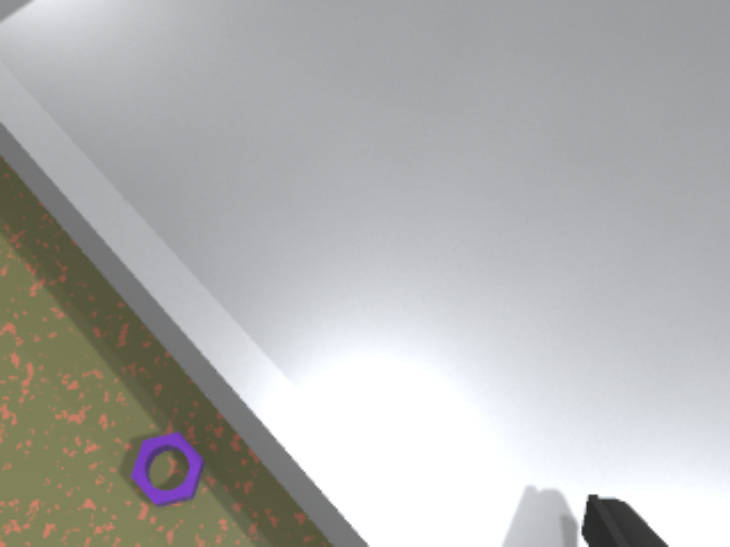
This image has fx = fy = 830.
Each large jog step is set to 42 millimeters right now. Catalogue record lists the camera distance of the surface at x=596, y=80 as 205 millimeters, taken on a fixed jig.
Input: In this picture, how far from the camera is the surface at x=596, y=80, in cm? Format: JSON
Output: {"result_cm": 20.5}
